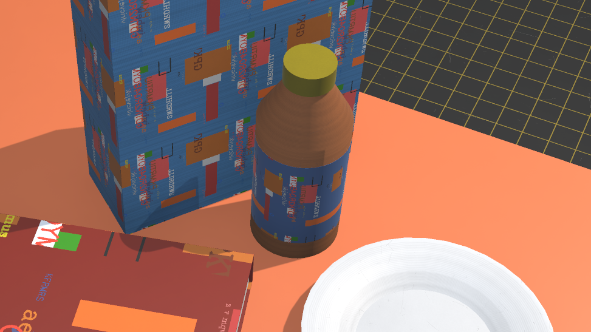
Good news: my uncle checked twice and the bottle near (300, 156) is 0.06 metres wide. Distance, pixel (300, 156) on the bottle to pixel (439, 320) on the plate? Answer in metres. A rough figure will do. 0.14 metres.
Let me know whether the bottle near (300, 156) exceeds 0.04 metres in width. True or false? True.
